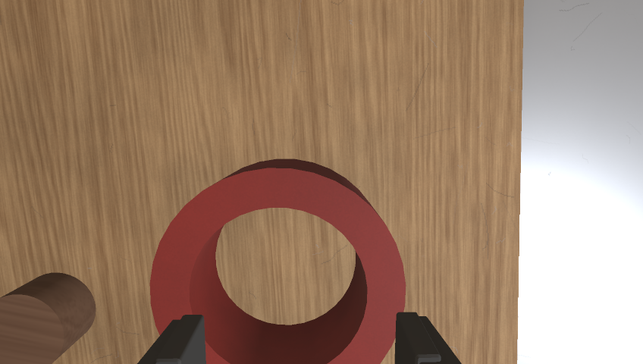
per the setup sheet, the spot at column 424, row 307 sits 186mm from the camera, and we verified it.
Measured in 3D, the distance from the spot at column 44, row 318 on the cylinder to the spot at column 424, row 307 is 156mm.
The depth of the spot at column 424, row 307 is 186mm.
